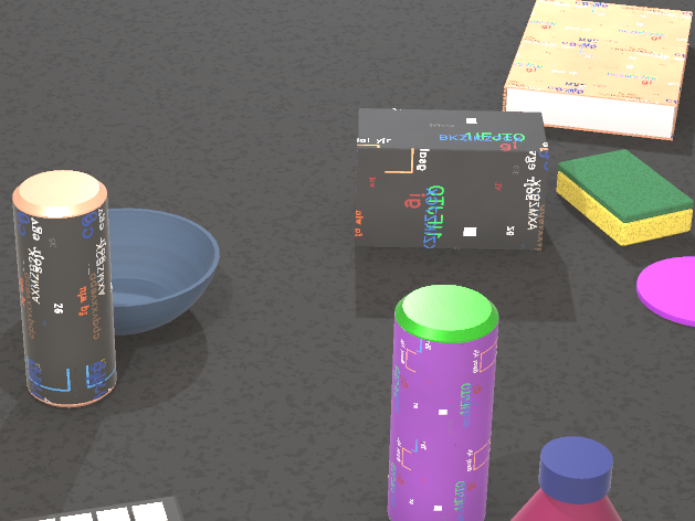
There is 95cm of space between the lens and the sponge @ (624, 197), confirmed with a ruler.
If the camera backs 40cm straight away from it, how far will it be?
135cm
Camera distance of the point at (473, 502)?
72.4cm
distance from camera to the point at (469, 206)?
92.4cm
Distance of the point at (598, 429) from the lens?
80.1cm
